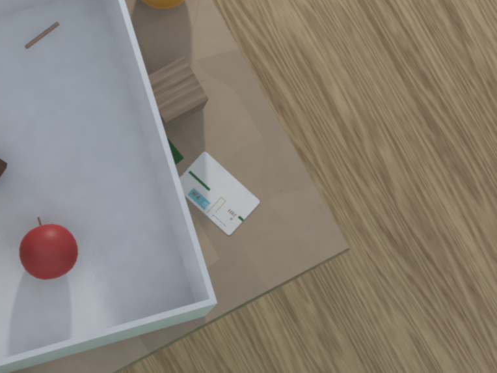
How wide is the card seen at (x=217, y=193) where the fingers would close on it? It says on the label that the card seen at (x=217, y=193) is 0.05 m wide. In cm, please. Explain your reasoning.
Physical size = 5.0 cm (given)
So the width is 5.0 cm.
